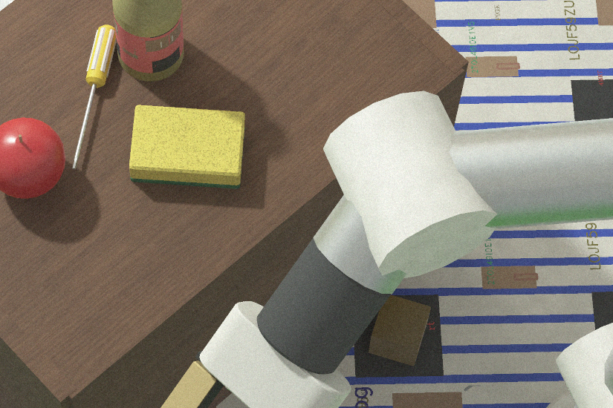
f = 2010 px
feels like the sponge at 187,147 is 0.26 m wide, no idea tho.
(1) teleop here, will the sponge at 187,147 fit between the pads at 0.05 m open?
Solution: nope
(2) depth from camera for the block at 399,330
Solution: Roughly 1.92 m from the viewpoint.
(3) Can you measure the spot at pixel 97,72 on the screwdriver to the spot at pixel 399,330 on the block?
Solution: It's about 0.42 m.
